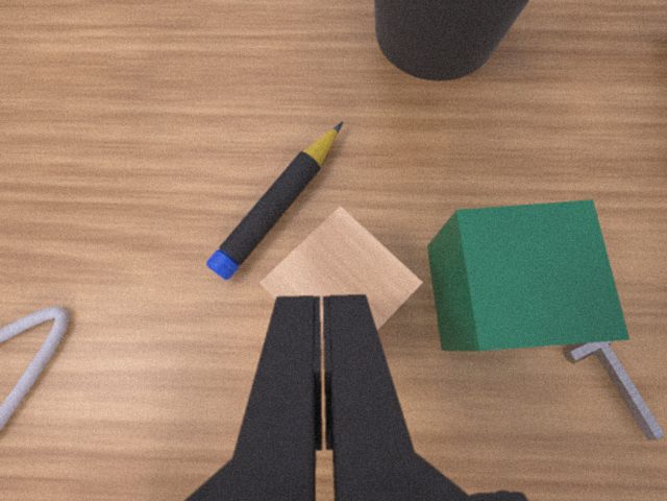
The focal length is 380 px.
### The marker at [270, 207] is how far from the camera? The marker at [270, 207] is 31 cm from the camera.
31 cm

